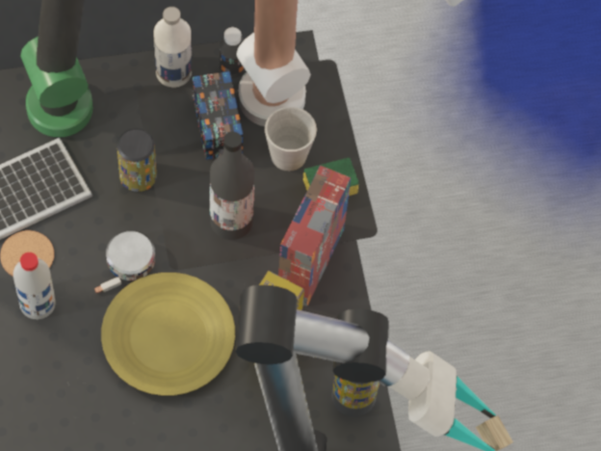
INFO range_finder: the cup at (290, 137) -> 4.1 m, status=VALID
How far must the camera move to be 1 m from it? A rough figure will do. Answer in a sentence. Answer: That would be 3.1 m.
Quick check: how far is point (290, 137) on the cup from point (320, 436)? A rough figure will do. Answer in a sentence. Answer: Taking depth into account, point (290, 137) on the cup and point (320, 436) are 0.7 m apart.
